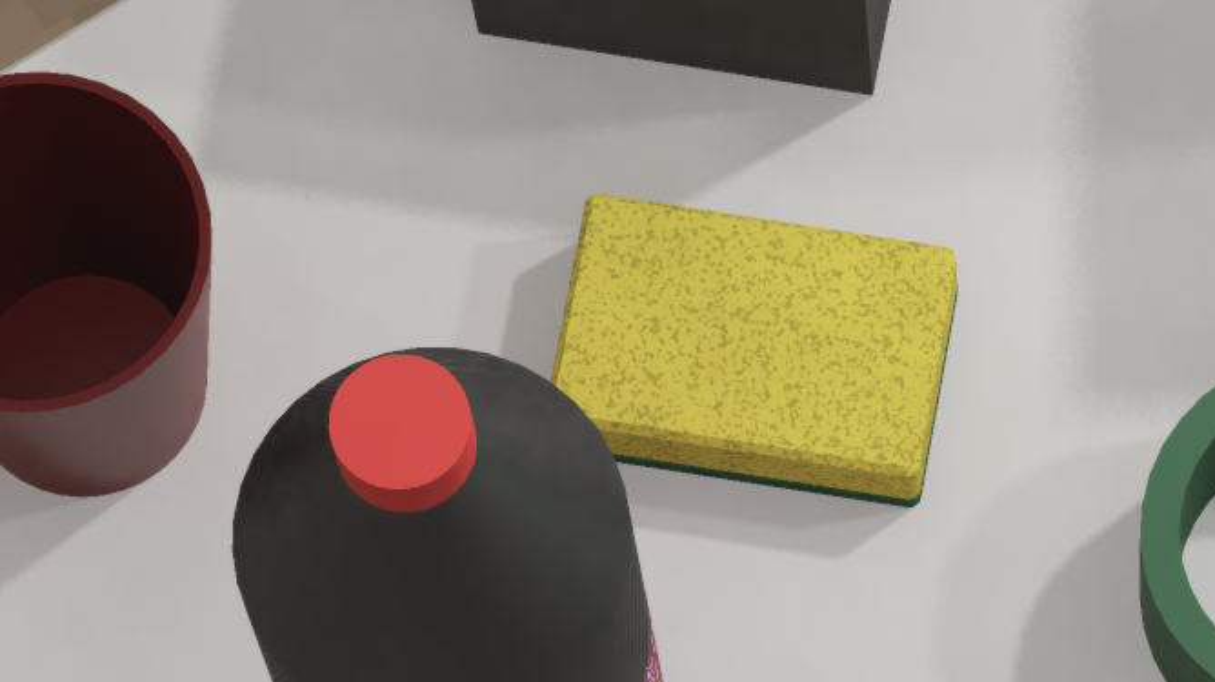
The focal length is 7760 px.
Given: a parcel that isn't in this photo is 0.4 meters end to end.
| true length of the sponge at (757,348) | 0.1 meters |
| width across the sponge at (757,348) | 0.07 meters |
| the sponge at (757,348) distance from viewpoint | 1.94 meters |
